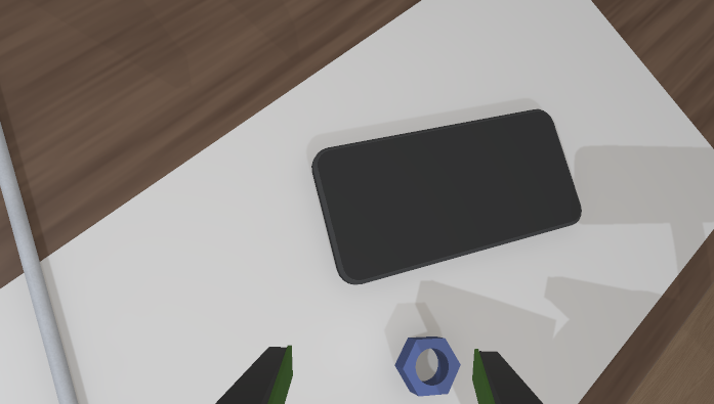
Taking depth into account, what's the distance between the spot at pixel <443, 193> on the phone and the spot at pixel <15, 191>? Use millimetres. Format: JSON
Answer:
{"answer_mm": 196}
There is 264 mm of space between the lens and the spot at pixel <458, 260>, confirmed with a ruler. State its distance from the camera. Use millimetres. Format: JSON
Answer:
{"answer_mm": 264}
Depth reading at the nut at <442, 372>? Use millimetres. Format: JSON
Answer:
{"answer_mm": 243}
